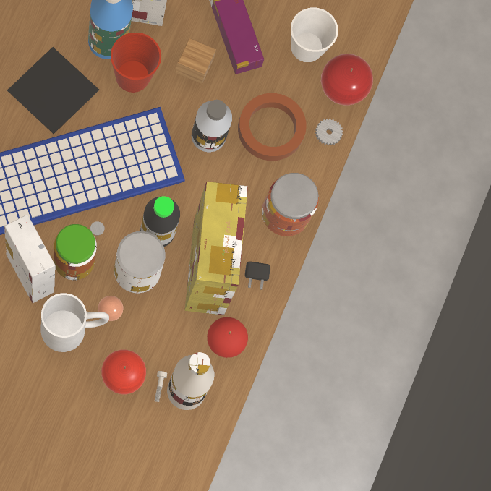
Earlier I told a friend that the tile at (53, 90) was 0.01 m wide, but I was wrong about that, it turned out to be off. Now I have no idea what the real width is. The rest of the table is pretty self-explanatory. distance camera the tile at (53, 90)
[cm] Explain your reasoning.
Physical span ≈ 10.4 cm
Edge pixels: (31, 112), (75, 68)
Apparent span = √((75 - 31)² + (112 - 68)²) = 62 px
Focal length ≈ 1720 px
Distance = focal length × physical span / apparent span = 1720 × 10.4 / 62 = 288.5 cm
